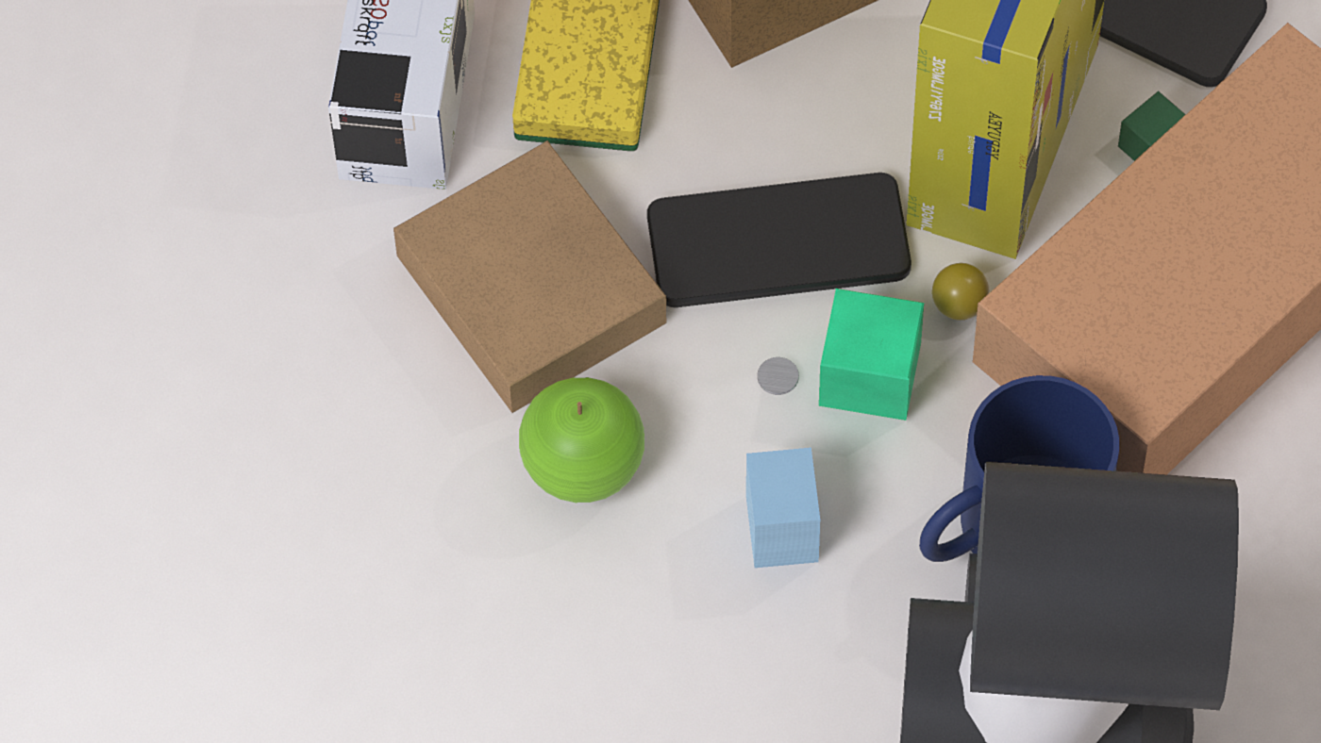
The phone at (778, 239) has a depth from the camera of 2.58 m.
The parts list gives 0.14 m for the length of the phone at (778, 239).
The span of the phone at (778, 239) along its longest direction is 0.14 m.
